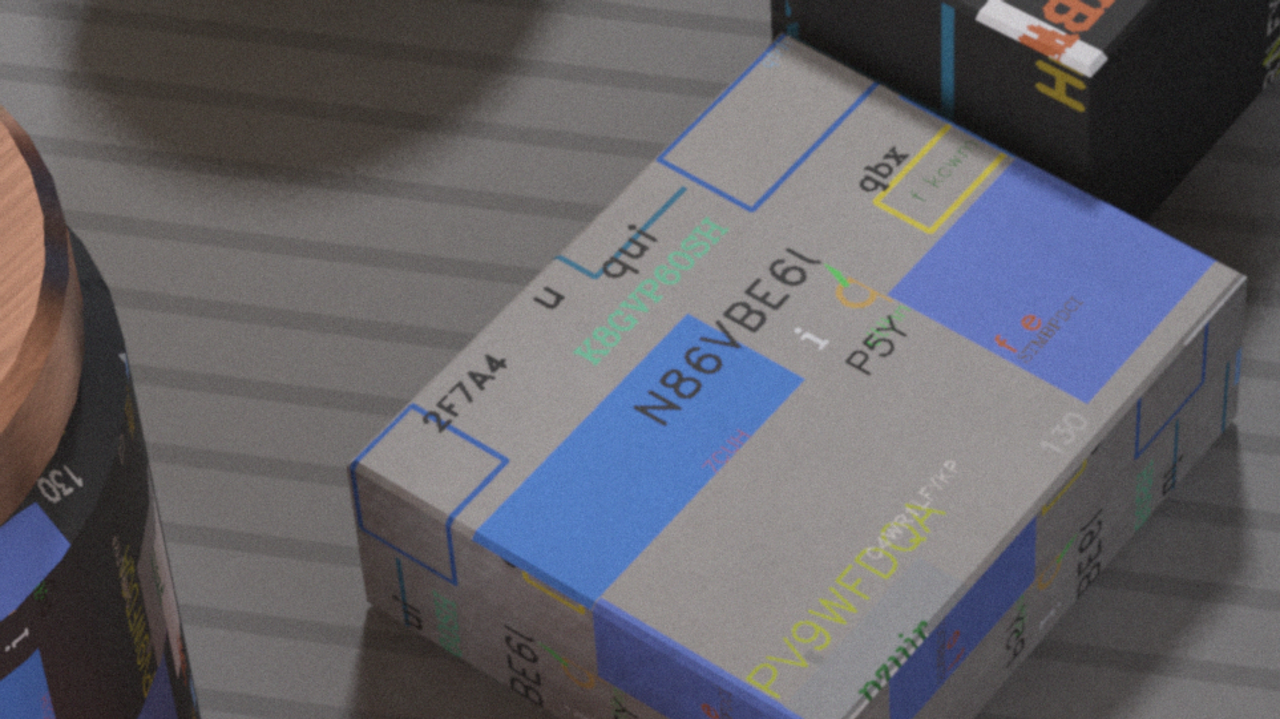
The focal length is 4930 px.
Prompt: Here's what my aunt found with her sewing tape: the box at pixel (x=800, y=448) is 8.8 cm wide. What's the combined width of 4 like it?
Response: 35.2 cm

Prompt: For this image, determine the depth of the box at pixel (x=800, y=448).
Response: 56.7 cm

